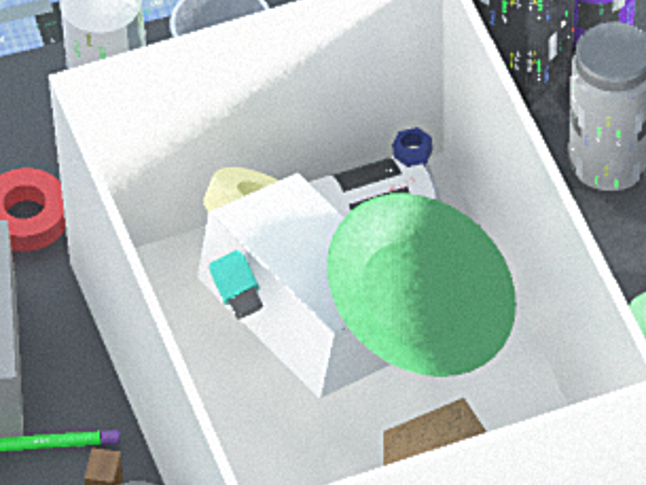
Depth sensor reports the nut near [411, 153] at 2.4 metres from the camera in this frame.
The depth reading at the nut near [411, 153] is 2.4 metres.
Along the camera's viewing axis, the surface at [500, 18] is 2.4 metres out.
